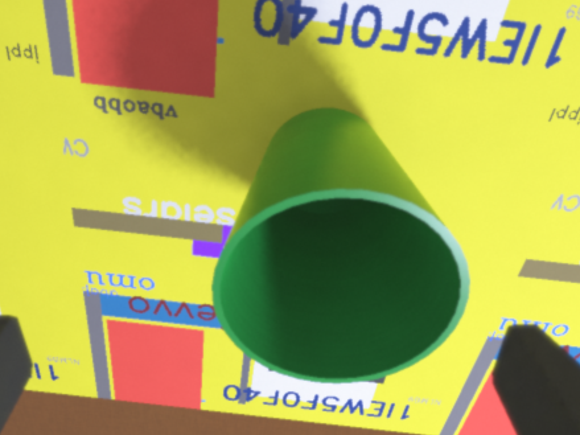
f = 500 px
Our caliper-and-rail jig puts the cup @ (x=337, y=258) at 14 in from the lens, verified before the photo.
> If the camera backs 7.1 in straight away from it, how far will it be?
21.1 in
